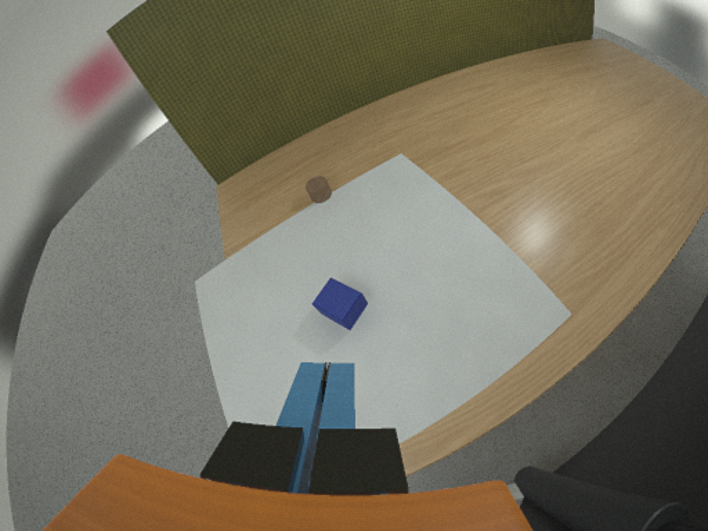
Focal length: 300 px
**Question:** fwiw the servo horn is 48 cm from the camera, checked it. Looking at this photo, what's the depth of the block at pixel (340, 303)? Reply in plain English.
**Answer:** 35.1 cm or so.

